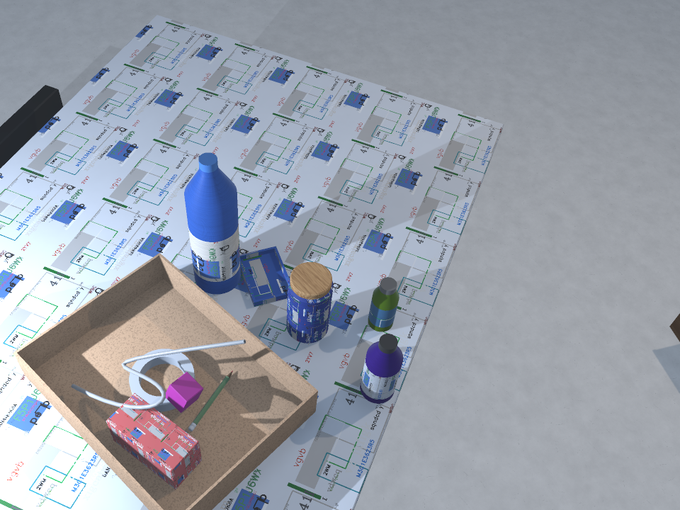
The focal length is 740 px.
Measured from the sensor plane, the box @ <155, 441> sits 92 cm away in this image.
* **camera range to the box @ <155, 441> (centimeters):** 92
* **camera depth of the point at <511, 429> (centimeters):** 185.6
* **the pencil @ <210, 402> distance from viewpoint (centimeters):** 101.7
